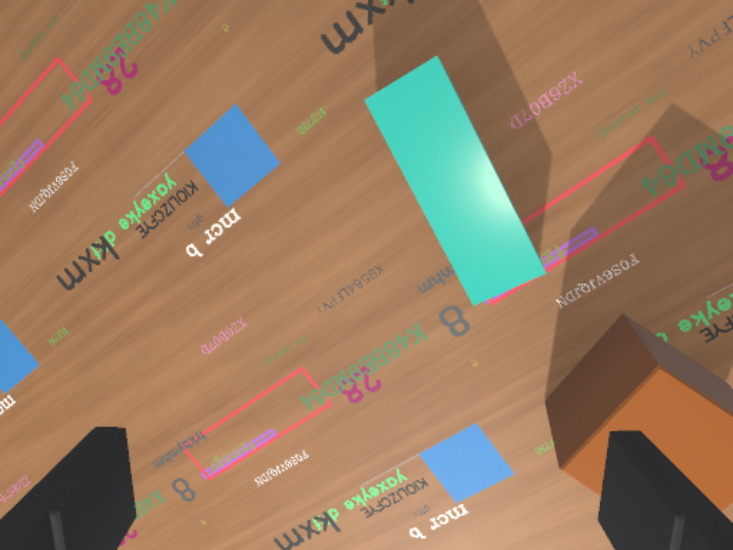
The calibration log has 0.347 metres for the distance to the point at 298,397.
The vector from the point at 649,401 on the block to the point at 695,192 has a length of 0.108 metres.
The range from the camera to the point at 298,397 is 0.347 metres.
